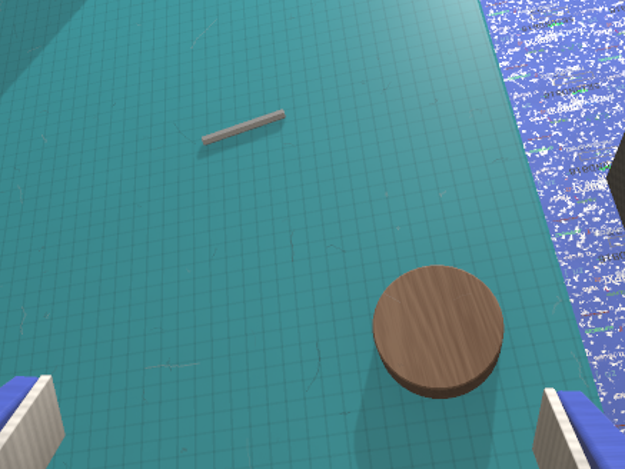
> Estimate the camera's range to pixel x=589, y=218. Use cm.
About 122.7 cm
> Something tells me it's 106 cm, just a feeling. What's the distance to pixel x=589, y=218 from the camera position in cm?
About 122.7 cm
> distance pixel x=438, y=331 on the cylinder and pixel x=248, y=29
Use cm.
About 24.9 cm
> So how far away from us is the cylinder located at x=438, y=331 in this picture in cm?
About 27.9 cm
